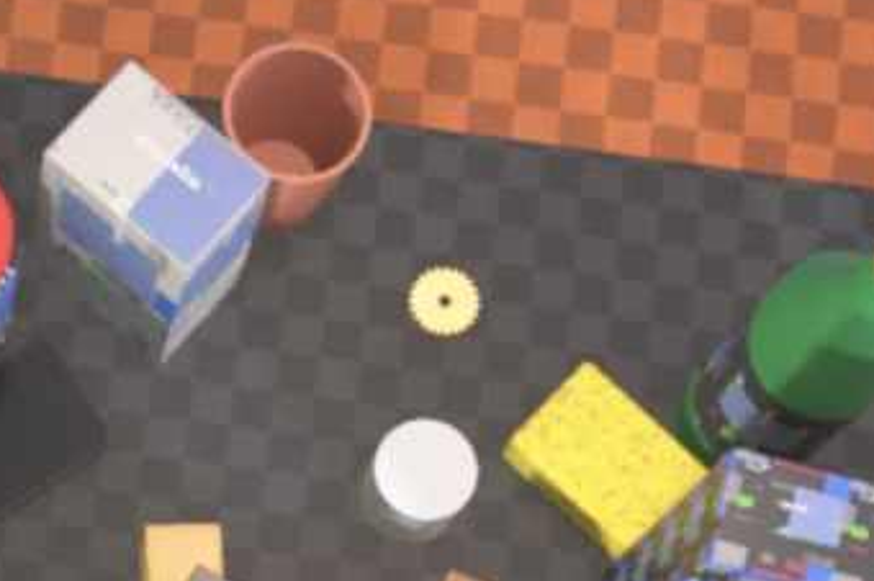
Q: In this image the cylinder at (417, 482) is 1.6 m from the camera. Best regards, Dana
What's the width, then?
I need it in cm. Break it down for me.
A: Distance = 160.0 cm (given)
Edges: (375, 453), (459, 508)
Span in the image = √((459 − 375)² + (508 − 453)²) = 100 px
Focal length ≈ 3010 px
Physical span = distance × span in the image / focal length = 160.0 × 100 / 3010 = 5.3 cm
